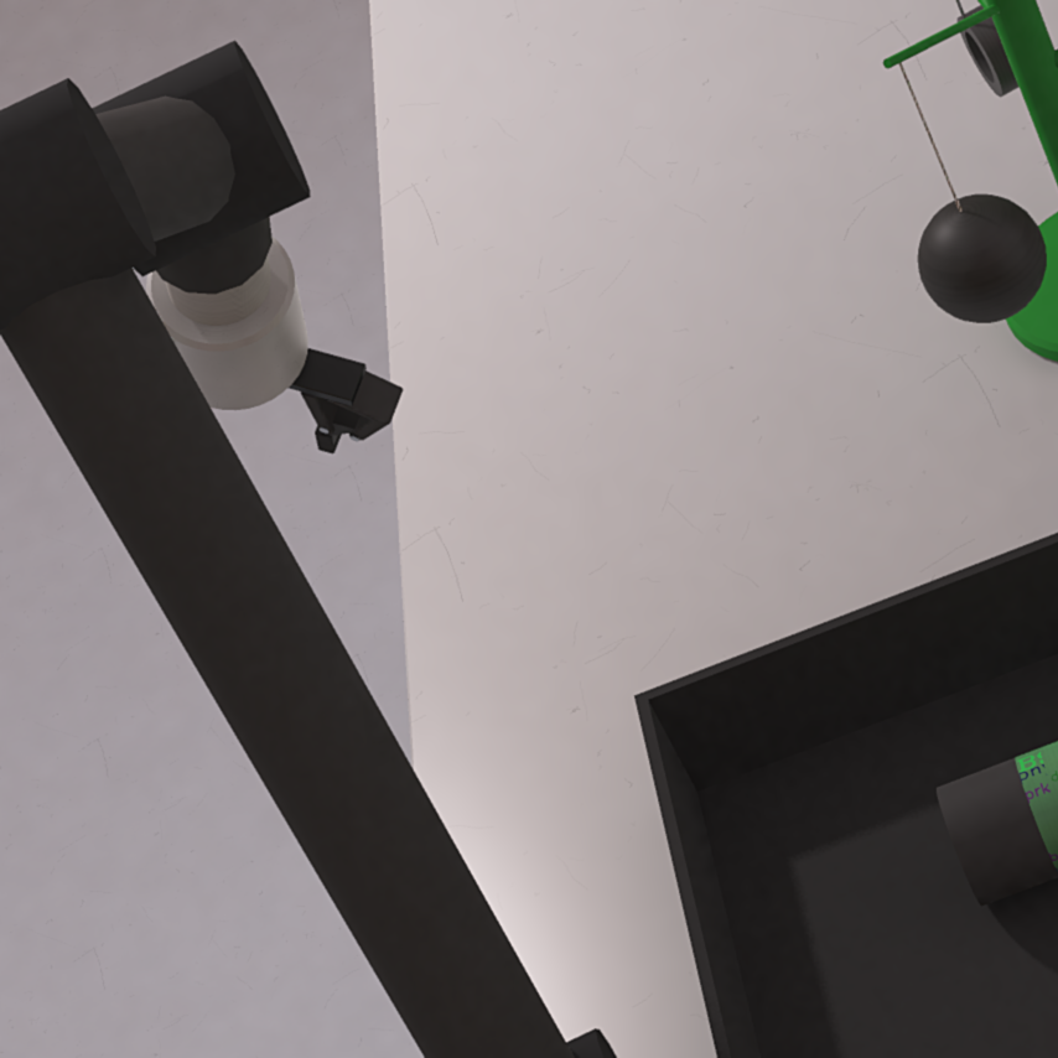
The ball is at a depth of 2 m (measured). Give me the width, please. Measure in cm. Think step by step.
Depth: about 200.0 cm (as stated)
Endpoints: (928, 223), (1034, 293)
Size in pixels = sqrt((1034 - 928)^2 + (293 - 223)^2) = 127 px
Focal length: about 4320 px
Real size = depth * size in pixels / focal length = 200.0 * 127 / 4320 = 5.9 cm
